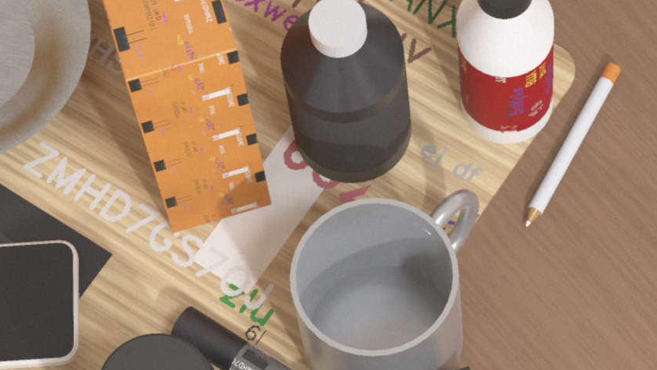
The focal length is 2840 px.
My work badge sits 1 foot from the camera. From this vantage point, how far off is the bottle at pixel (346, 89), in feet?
Close to 5 feet.
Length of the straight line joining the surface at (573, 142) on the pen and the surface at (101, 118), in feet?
1 foot
